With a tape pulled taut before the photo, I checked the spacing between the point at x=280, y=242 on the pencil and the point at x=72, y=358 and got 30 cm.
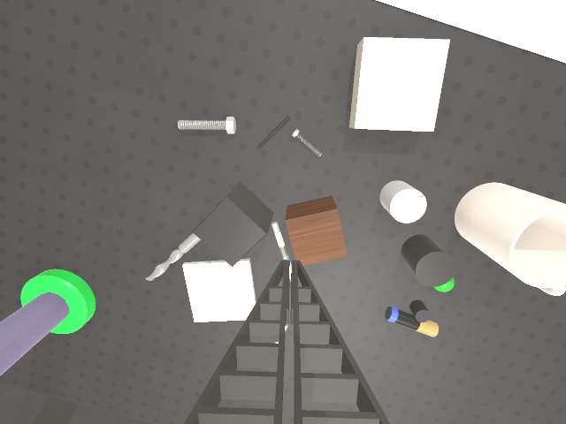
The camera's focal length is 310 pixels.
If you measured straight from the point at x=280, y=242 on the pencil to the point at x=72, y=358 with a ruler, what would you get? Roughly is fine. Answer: 30 cm
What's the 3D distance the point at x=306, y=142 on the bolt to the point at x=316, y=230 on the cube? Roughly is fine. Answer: 8 cm
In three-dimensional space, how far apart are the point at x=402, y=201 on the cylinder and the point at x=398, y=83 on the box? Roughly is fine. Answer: 9 cm
